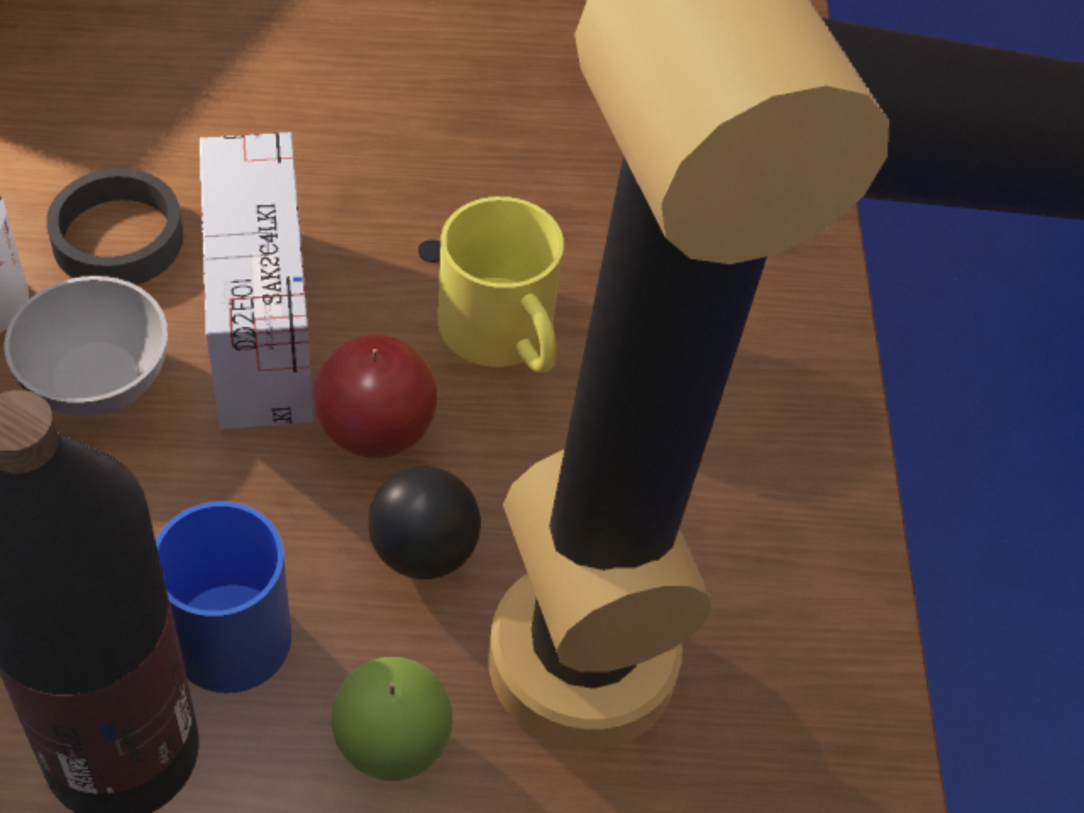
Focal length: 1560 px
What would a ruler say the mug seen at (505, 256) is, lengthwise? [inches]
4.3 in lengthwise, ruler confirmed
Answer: 4.3 in
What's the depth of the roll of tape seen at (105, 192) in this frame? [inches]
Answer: 43.5 in
